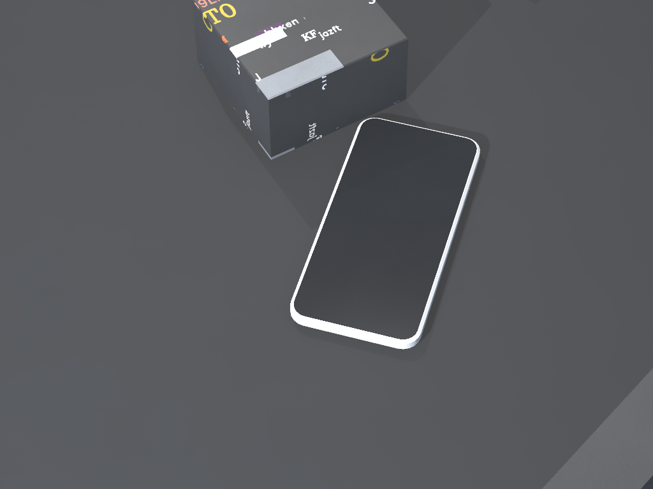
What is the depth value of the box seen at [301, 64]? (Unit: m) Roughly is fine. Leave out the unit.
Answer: 1.1
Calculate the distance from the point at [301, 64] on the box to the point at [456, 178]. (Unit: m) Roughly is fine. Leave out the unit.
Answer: 0.11
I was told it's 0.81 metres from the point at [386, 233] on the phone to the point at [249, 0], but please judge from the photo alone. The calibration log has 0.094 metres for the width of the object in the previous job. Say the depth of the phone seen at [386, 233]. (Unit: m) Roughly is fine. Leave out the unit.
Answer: 1.08
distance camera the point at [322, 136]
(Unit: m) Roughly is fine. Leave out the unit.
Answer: 1.13
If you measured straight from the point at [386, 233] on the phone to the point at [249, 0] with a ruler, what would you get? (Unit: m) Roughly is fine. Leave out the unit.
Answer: 0.17
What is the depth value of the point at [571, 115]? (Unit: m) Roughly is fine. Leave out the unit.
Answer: 1.15
